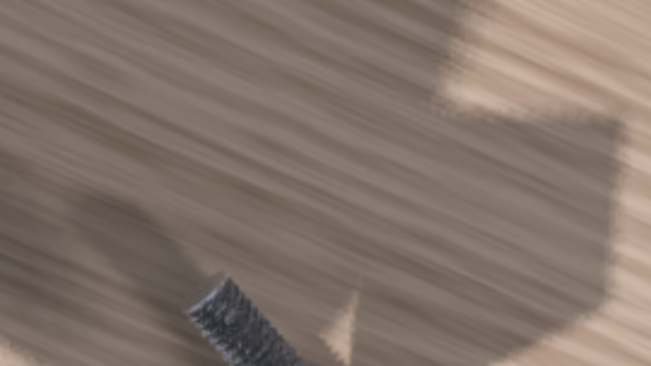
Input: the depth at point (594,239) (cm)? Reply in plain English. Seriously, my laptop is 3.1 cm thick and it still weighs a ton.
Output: Close to 15.1 cm.
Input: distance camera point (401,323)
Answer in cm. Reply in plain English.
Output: I'd estimate 15.1 cm.
